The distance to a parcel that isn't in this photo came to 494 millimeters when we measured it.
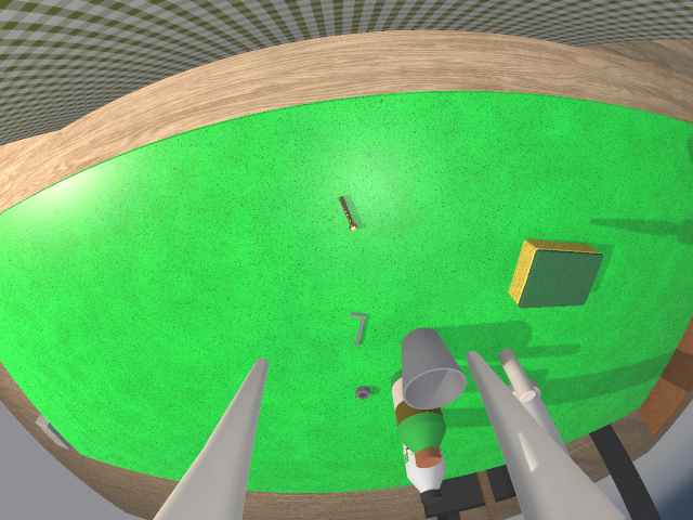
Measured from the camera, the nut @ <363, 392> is 416 millimeters away.
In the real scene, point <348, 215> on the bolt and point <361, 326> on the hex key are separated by 140 millimeters, point to point.
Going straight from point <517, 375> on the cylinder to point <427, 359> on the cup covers 152 millimeters.
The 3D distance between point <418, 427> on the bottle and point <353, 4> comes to 718 millimeters.
